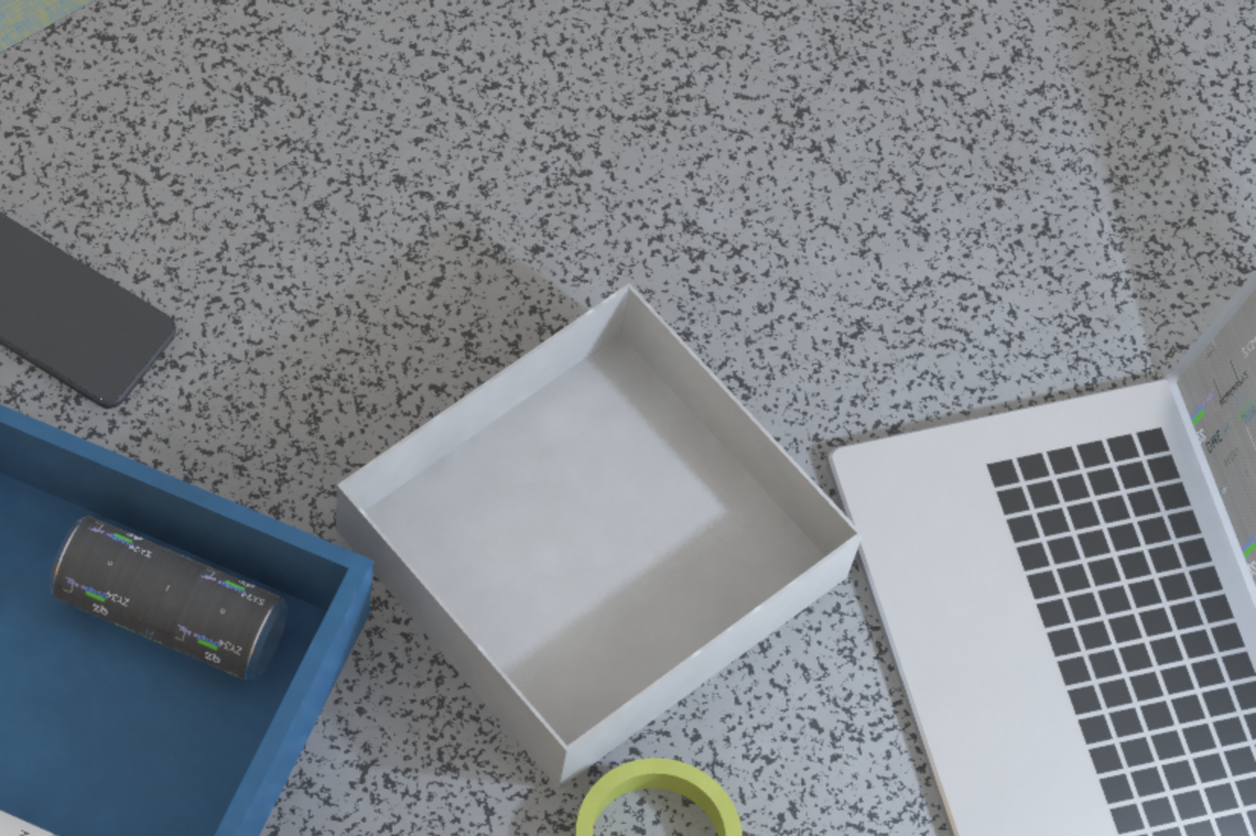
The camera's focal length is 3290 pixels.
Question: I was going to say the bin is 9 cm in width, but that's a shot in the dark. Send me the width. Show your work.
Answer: Distance ~ 193.9 cm
Endpoints: (437, 645), (750, 414)
Span in pixels = sqrt((750 - 437)**2 + (645 - 414)**2) = 389 px
True span = distance * span in pixels / focal length = 193.9 * 389 / 3290 = 22.9 cm
